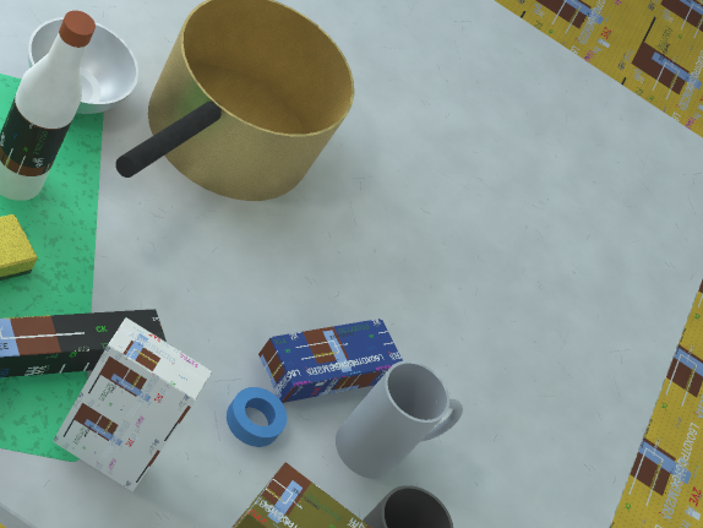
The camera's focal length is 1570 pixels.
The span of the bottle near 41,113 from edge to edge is 0.06 m.
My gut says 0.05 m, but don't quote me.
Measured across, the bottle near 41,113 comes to 0.06 m.
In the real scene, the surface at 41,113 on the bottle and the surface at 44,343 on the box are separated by 0.22 m, point to point.
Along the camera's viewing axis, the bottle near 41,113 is 1.49 m out.
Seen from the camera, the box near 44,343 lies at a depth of 1.45 m.
